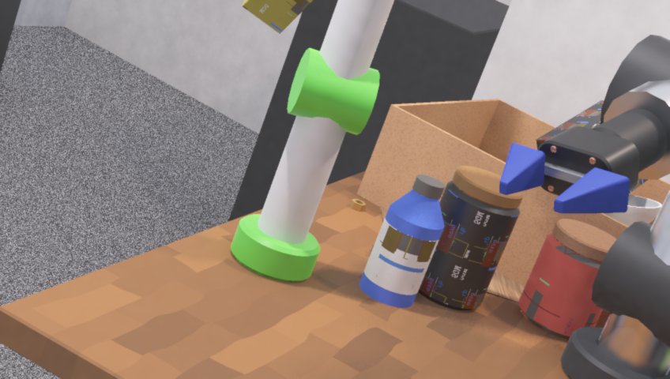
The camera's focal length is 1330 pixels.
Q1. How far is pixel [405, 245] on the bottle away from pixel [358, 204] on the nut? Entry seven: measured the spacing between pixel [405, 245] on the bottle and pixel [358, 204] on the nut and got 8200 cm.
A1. That 8200 cm doesn't fit this picture. I'd estimate 26.4 cm.

